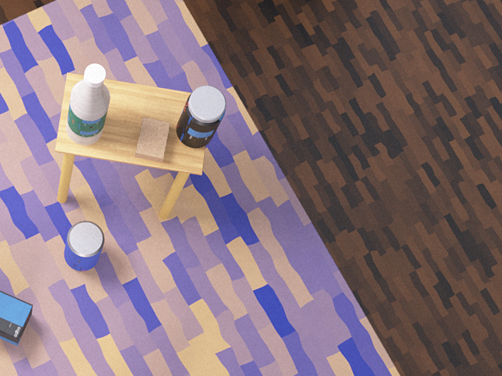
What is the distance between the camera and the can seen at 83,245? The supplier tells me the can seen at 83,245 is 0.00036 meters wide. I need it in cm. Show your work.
0.00036 meters can't be right, so I'll go by the picture.
Physical span ≈ 6.3 cm
Edge pixels: (67, 240), (101, 251)
Span in pixels = √((101 - 67)² + (251 - 240)²) = 36 px
Focal length ≈ 1170 px
Distance from the camera = focal length × physical span / span in pixels = 1170 × 6.3 / 36 = 204.8 cm
